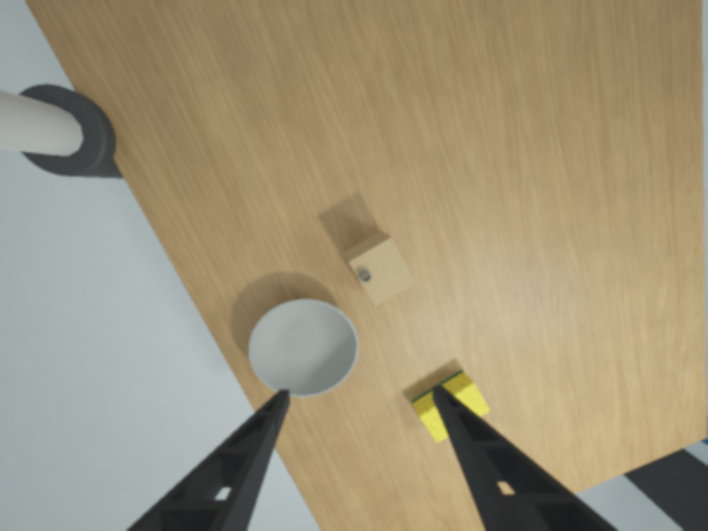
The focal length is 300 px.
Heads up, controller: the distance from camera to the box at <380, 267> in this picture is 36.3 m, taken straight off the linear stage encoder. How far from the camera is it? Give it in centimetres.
36.3 m can't be right. It looks like about 36.3cm.
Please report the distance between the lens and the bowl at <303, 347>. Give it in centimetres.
Approx. 43cm.
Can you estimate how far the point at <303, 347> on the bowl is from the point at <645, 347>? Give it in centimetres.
Approx. 58cm.
